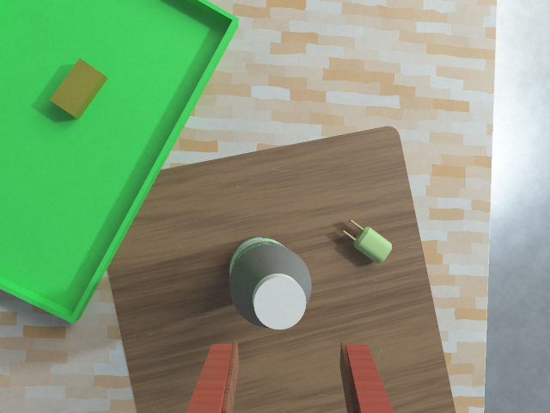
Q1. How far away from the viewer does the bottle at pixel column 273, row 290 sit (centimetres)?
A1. about 24.3 centimetres

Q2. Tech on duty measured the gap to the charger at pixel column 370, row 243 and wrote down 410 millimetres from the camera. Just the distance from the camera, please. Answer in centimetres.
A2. 41 centimetres

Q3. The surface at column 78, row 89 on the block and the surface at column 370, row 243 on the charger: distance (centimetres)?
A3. about 30.4 centimetres

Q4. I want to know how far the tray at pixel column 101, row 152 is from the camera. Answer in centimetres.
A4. about 39.8 centimetres

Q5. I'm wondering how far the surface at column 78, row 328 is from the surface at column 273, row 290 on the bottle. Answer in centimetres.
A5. about 24.8 centimetres

